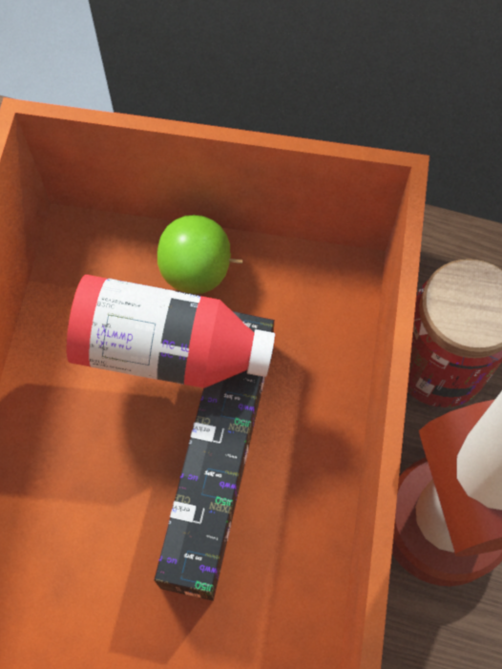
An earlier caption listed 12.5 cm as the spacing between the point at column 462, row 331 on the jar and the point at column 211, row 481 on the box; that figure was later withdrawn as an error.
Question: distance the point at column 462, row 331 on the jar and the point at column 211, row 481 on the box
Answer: about 19.2 cm

